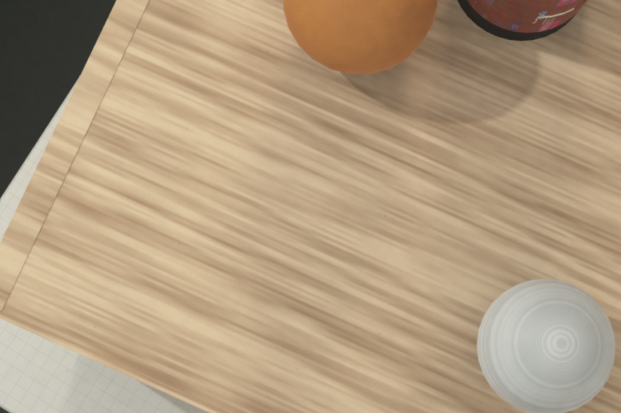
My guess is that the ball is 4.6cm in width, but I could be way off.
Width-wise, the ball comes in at 6cm.
